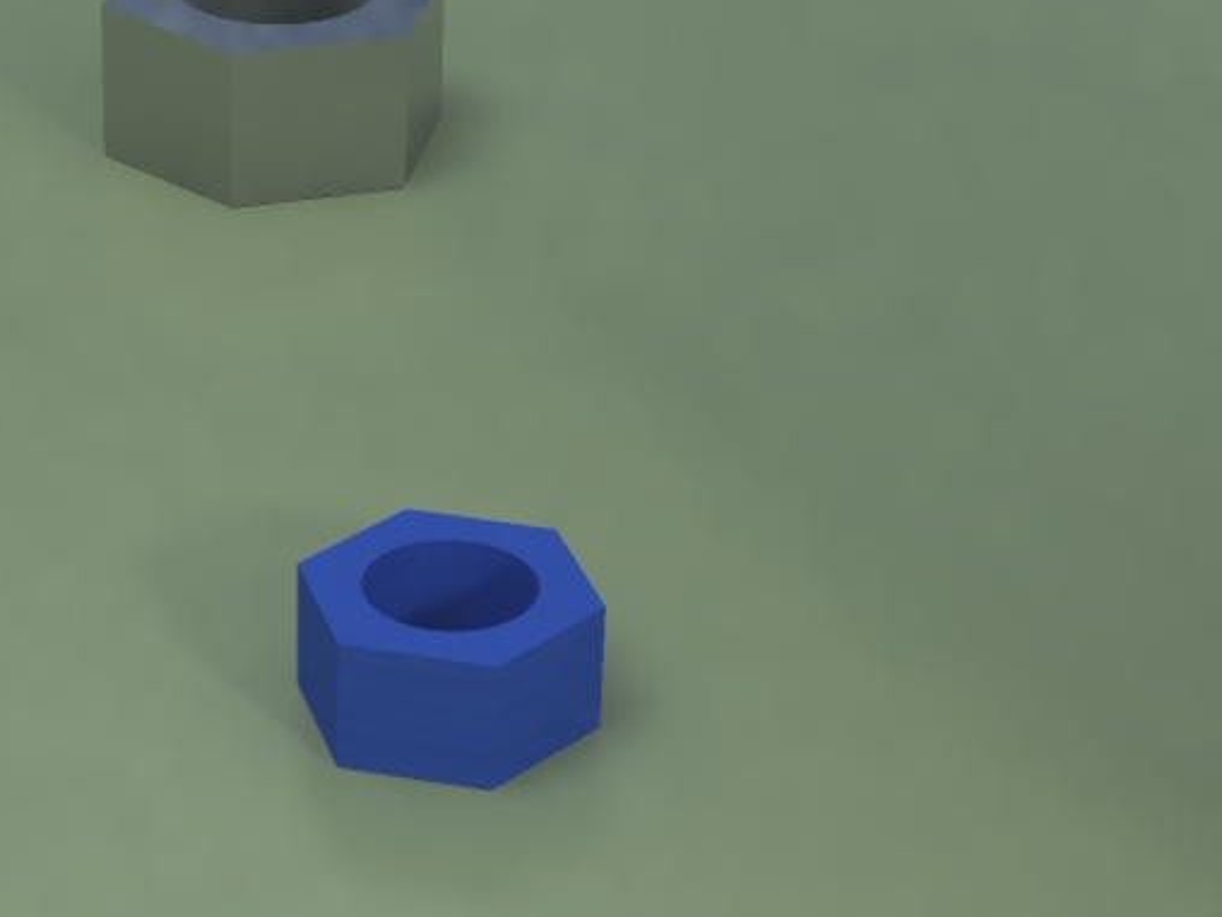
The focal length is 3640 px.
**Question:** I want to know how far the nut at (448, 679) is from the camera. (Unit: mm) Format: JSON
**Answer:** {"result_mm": 329}

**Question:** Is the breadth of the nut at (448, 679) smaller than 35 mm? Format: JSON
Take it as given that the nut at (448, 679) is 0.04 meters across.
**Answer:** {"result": false}

